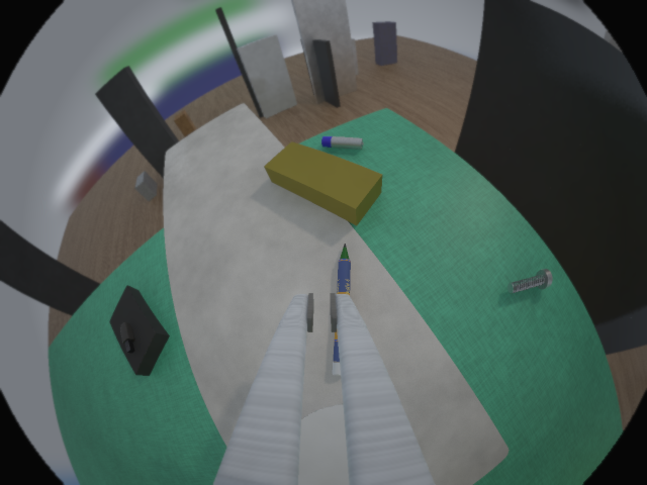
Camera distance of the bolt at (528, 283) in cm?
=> About 13.2 cm.
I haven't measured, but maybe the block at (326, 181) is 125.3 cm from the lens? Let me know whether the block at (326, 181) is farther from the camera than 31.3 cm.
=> No.
